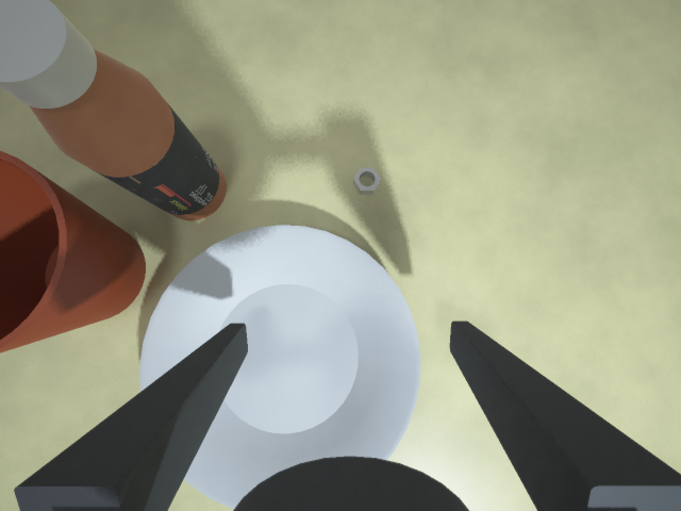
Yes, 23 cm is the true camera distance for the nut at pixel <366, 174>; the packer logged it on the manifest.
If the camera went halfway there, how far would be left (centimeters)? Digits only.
11.5
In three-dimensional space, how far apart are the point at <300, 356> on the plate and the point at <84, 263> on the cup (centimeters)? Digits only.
12.6
